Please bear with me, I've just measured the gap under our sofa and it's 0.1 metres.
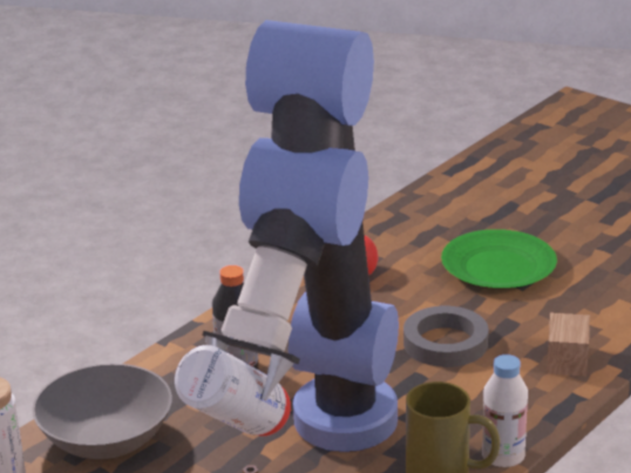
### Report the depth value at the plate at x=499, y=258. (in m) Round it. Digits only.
2.3

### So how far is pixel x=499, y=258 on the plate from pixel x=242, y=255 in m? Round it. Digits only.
1.7

